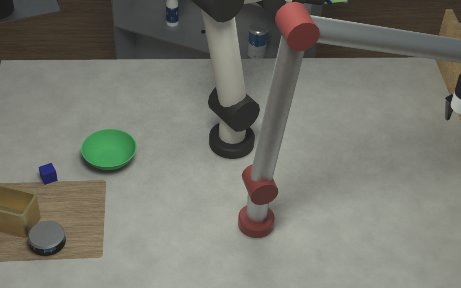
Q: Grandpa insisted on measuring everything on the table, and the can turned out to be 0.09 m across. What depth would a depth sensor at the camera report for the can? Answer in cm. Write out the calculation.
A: Actual size ≈ 9.0 cm (from the question)
Opposite edges: (28, 242), (64, 234)
Size in the image = √((64 − 28)² + (242 − 234)²) = 37 px
Focal length ≈ 770 px
Distance = focal length × actual size / size in the image = 770 × 9.0 / 37 = 187.3 cm
